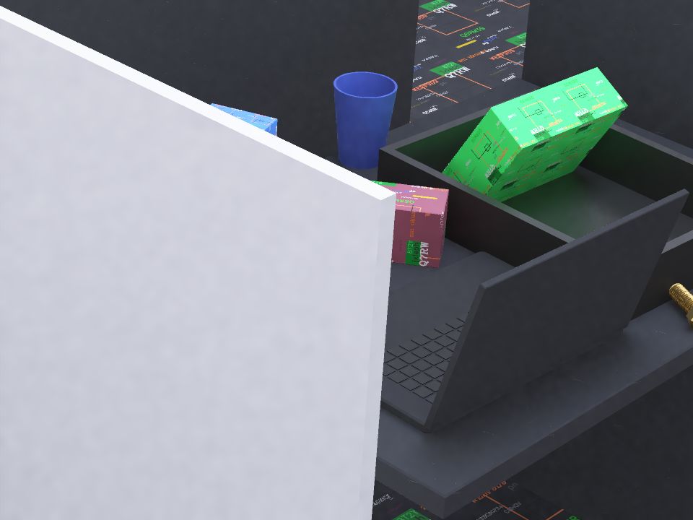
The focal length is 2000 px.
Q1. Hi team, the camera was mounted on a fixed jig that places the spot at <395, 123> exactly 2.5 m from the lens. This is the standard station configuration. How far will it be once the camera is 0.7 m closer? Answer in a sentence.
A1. That would be 1.8 m.

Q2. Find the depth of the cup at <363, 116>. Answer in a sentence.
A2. It's 2.09 m away.

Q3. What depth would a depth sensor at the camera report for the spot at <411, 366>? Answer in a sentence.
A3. It's 1.77 m away.

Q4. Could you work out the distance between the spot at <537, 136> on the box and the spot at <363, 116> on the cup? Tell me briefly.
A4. 0.21 m

